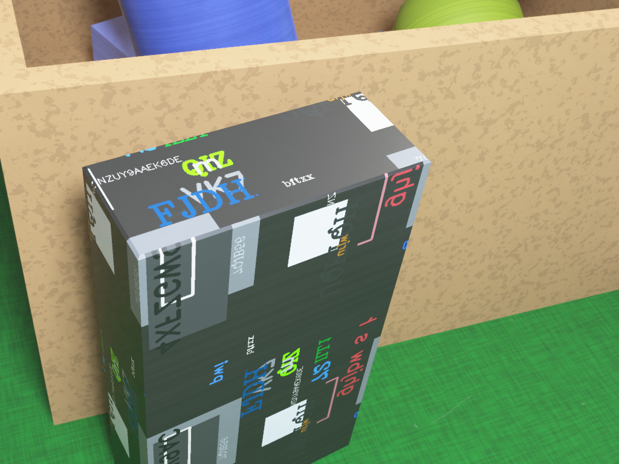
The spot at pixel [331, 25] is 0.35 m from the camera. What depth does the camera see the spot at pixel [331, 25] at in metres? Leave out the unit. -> 0.35
